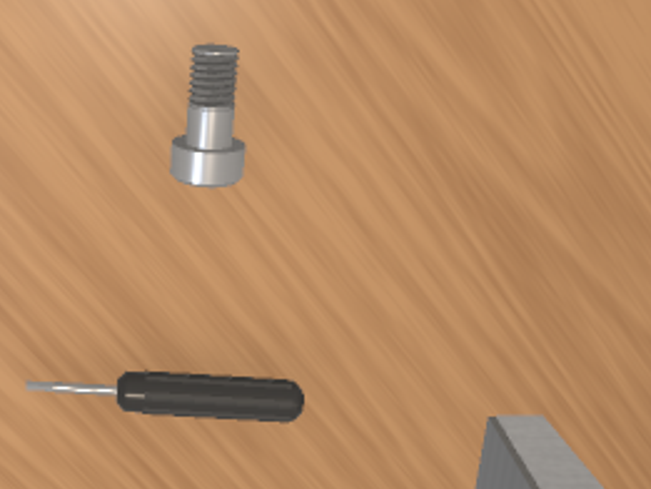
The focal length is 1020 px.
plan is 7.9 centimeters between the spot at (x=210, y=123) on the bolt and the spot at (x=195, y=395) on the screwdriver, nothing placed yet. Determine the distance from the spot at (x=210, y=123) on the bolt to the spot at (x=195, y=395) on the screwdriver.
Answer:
10.4 centimeters
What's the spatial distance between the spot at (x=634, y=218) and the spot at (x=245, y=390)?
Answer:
15.2 centimeters
